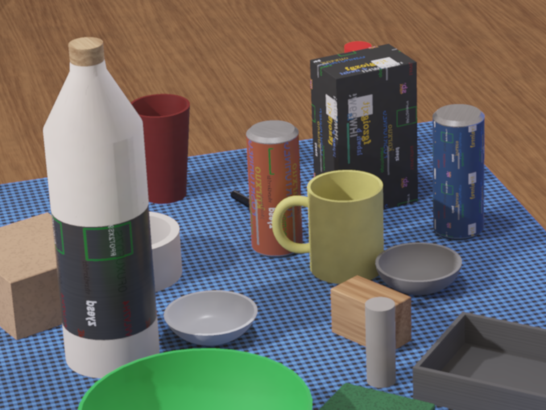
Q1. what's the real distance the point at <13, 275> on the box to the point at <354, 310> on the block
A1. ~1.1 ft

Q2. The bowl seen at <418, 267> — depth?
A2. ~6.4 ft

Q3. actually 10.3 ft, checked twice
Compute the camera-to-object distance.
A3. 10.3 ft

